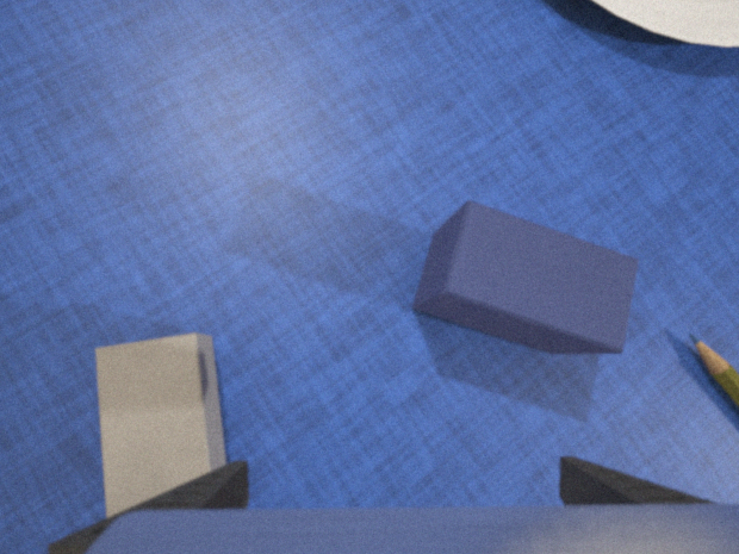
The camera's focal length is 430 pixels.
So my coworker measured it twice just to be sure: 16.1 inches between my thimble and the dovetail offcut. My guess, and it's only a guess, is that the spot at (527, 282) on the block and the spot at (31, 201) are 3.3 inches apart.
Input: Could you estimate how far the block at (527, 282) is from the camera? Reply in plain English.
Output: The block at (527, 282) has a depth from the camera of 6.5 inches.
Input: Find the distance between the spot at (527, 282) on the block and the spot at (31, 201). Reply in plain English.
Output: The straight-line distance between the spot at (527, 282) on the block and the spot at (31, 201) is 8.8 inches.
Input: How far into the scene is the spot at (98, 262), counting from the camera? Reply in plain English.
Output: Measured from the camera, the spot at (98, 262) is 7.6 inches away.
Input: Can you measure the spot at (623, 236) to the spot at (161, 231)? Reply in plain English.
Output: The straight-line distance between the spot at (623, 236) and the spot at (161, 231) is 9.4 inches.
